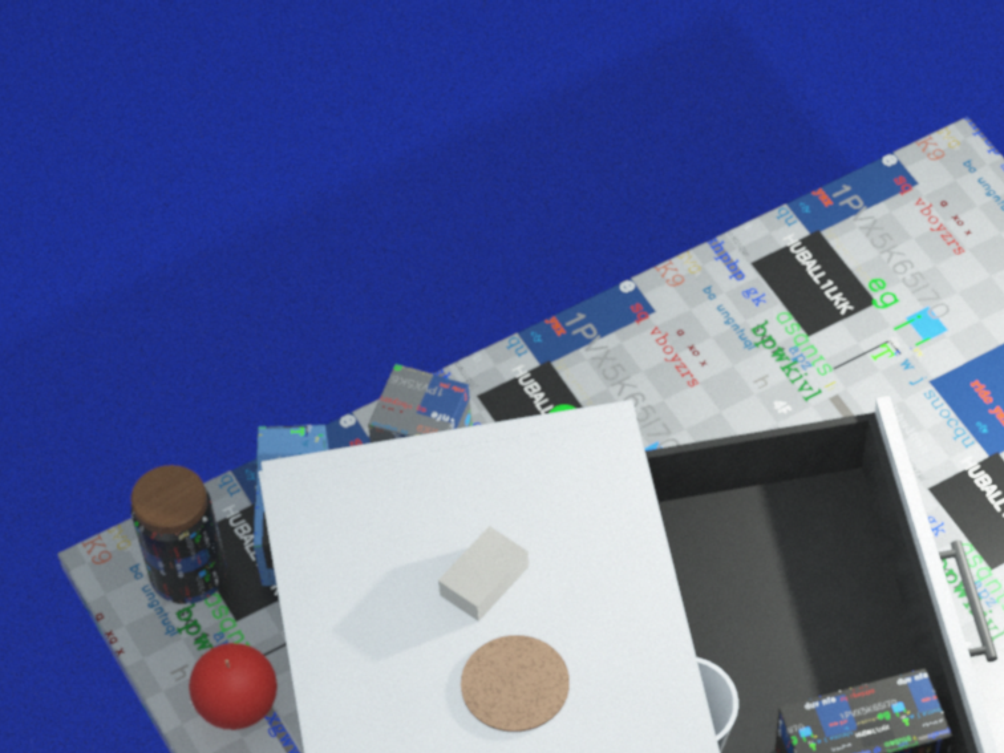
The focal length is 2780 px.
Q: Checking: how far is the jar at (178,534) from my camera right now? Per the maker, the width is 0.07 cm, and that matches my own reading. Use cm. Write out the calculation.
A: 0.07 cm can't be right, so I'll go by the picture.
True size ≈ 7.0 cm
Edges: (139, 544), (217, 525)
Size in the image = √((217 − 139)² + (544 − 525)²) = 80 px
Depth = focal length × true size ÷ size in the image = 2780 × 7.0 ÷ 80 = 243.2 cm
